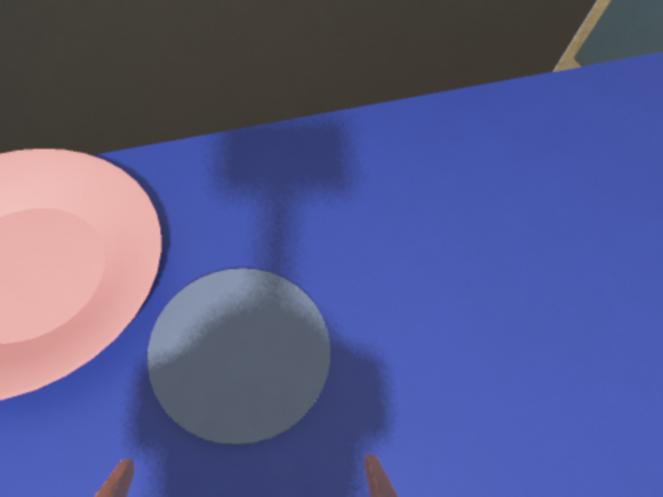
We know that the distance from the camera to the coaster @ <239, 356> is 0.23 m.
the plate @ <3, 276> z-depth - 0.235 m
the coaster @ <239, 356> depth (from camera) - 0.23 m
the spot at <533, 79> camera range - 0.387 m
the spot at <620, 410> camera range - 0.247 m
